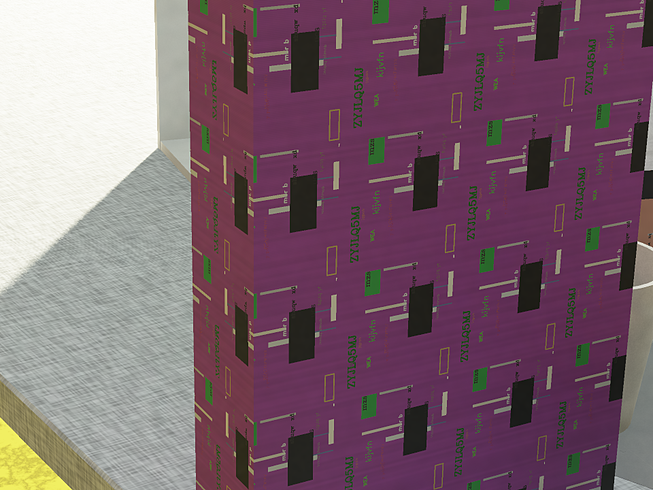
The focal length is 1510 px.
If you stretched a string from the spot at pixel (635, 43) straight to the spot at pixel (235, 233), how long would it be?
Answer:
~19.5 centimetres.
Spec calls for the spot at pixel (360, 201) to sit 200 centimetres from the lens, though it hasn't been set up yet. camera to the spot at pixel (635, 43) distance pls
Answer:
~65.4 centimetres.
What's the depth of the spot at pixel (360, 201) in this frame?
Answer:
~61 centimetres.
